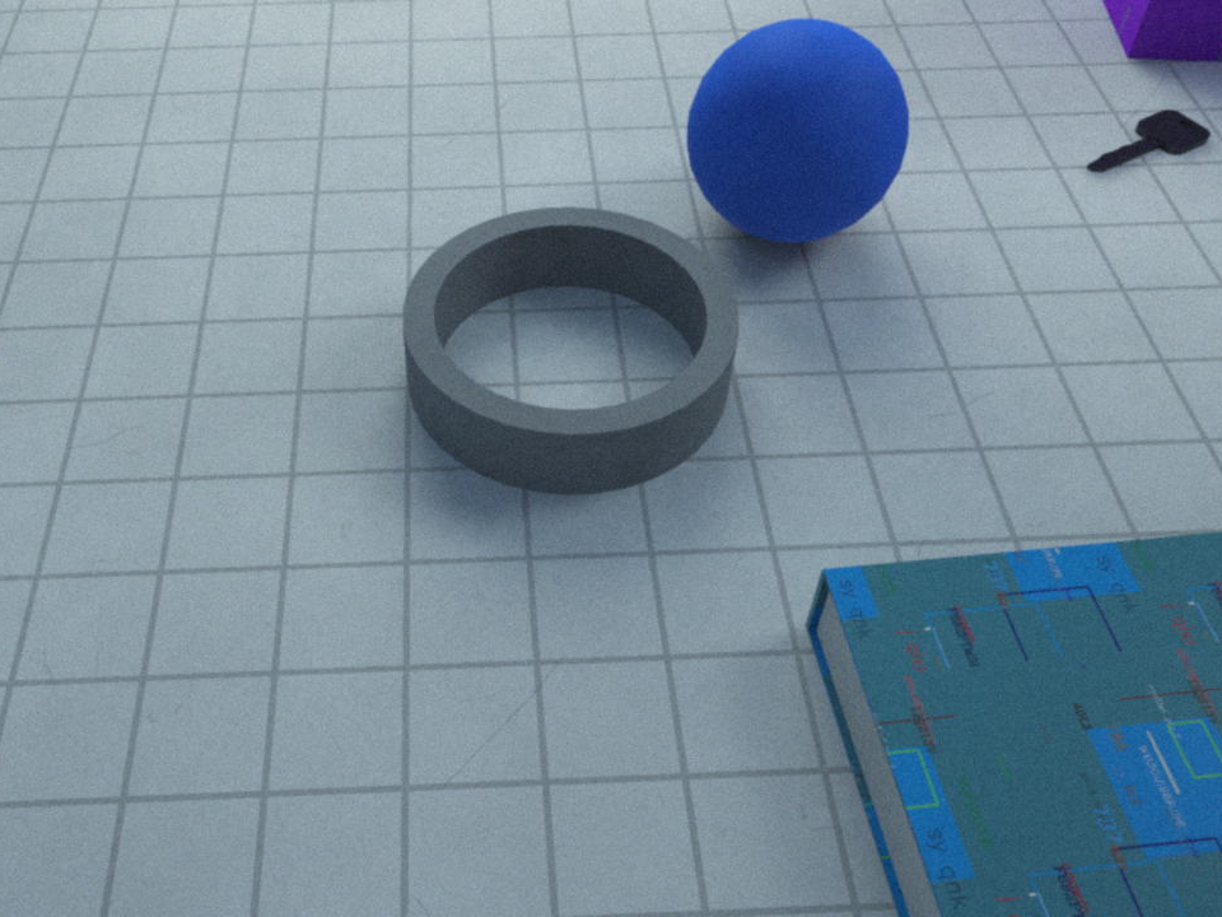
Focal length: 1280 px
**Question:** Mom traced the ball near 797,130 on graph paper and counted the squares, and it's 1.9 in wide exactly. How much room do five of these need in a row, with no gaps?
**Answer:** 9.5 in

